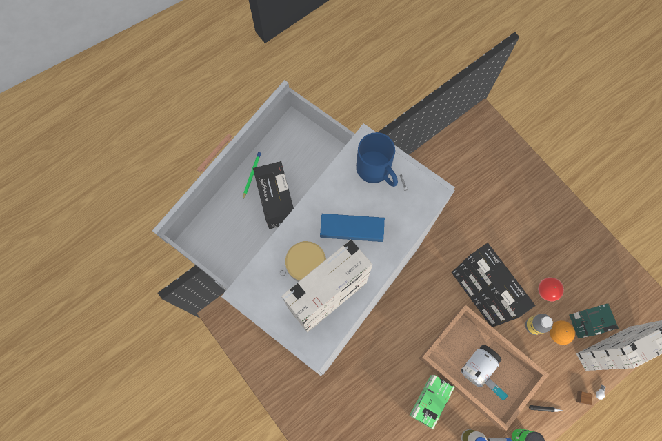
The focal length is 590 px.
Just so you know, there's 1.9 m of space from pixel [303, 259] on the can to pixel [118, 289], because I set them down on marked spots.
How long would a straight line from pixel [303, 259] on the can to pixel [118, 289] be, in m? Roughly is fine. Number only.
1.9

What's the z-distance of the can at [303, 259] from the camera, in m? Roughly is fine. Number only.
1.3

